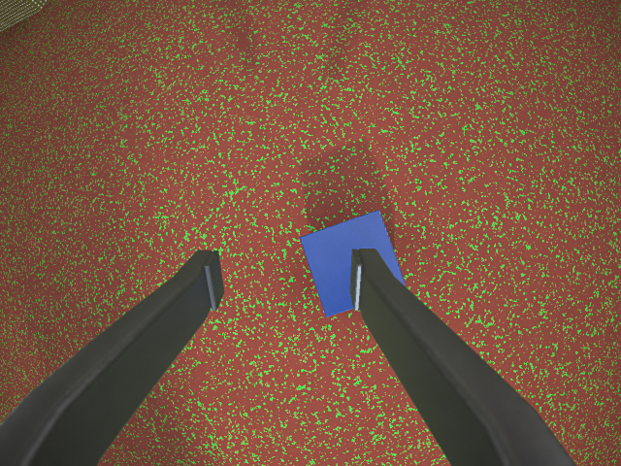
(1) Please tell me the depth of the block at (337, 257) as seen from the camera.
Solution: Approx. 8.1 inches
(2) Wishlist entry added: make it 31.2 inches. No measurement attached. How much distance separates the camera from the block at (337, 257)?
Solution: Approx. 8.1 inches
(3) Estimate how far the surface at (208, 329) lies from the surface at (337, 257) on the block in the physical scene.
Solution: Approx. 5.7 inches
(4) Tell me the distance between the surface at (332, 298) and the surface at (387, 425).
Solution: Approx. 5.5 inches
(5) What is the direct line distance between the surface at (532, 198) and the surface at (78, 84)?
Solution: Approx. 22.3 inches
